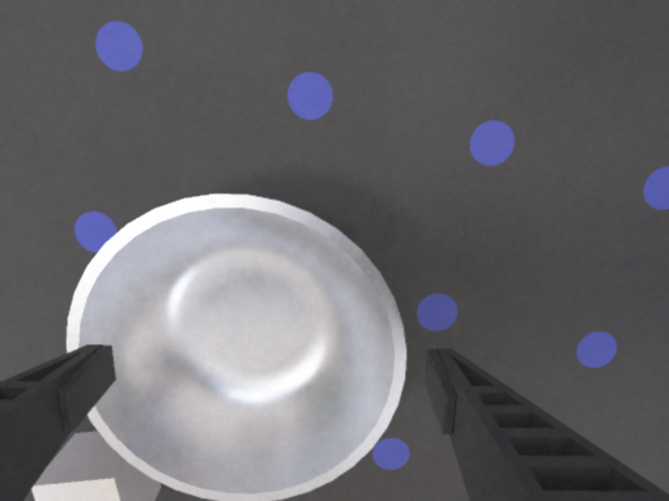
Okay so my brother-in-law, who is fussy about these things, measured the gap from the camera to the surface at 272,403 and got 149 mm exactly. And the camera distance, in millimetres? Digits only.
149
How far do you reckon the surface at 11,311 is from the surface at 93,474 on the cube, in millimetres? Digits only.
56
